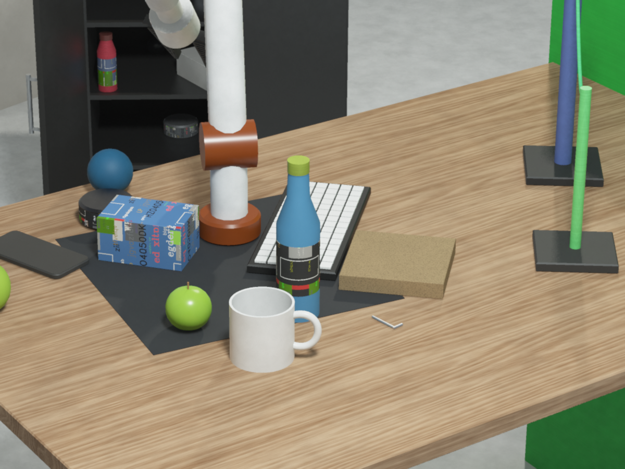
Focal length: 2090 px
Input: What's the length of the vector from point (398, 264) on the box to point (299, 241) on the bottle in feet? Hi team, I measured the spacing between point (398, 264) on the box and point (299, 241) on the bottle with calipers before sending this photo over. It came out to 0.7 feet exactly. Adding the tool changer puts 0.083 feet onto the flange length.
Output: 0.7 feet.
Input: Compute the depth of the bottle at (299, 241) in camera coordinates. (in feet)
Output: 9.1 feet.
